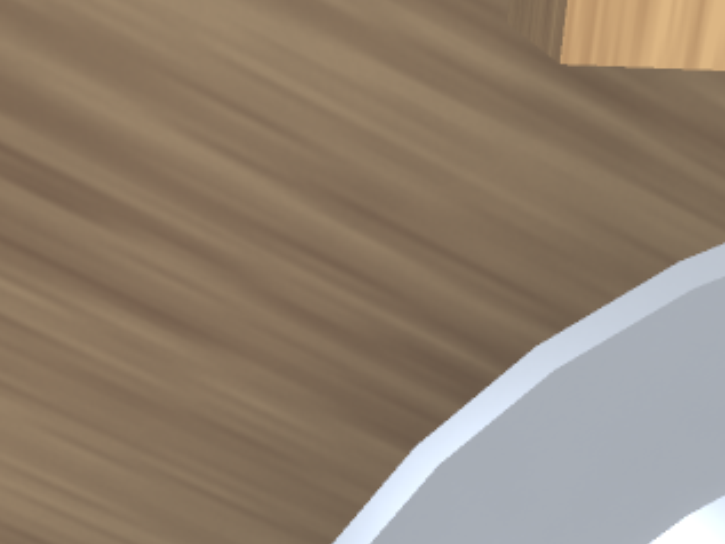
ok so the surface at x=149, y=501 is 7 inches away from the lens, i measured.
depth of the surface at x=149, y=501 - 7 inches
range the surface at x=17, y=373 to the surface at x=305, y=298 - 1.6 inches
